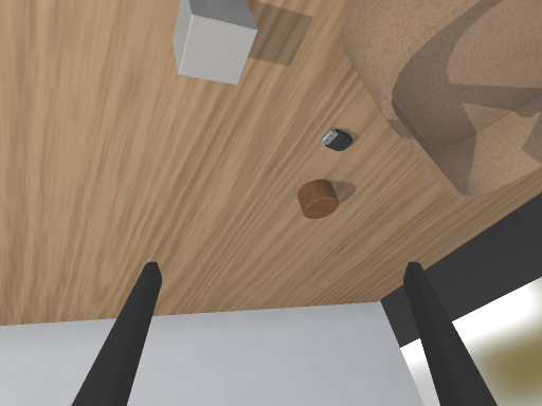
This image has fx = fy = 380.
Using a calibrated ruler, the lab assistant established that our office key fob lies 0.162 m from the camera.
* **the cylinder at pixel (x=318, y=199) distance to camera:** 0.38 m
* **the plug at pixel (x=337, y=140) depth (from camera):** 0.335 m
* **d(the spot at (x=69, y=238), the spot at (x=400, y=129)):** 0.32 m
